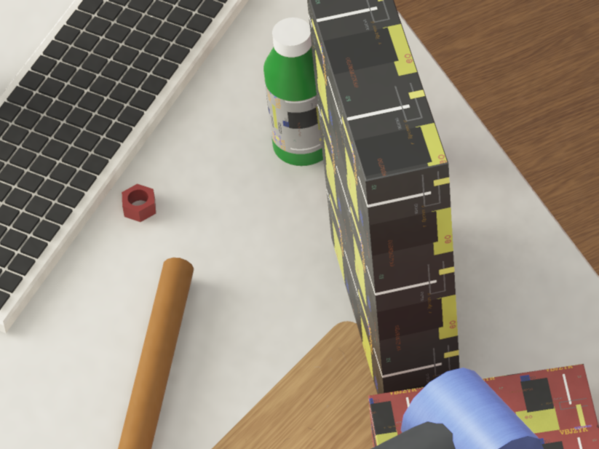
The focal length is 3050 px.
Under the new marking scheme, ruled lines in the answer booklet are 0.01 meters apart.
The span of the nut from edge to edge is 0.03 meters.
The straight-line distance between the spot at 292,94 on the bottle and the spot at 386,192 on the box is 0.32 meters.
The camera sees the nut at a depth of 2.44 meters.
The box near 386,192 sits 2.08 meters from the camera.
